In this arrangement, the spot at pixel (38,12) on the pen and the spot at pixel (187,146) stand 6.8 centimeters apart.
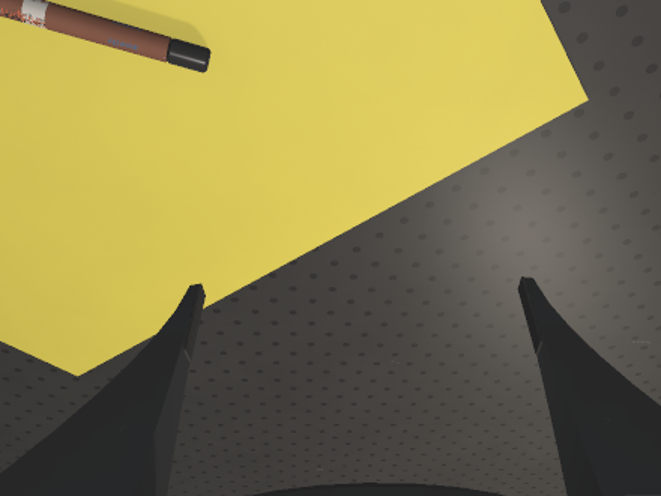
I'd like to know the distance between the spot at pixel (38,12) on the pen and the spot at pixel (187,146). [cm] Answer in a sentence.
The distance from the spot at pixel (38,12) on the pen to the spot at pixel (187,146) is 6.8 centimeters.
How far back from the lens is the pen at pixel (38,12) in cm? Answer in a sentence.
The pen at pixel (38,12) sits 17.6 centimeters from the camera.
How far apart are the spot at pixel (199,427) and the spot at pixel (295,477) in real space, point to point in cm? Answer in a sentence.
The 3D distance between the spot at pixel (199,427) and the spot at pixel (295,477) comes to 11.5 centimeters.
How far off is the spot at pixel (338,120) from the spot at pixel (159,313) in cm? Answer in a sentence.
The spot at pixel (159,313) and the spot at pixel (338,120) are 15.6 centimeters apart.
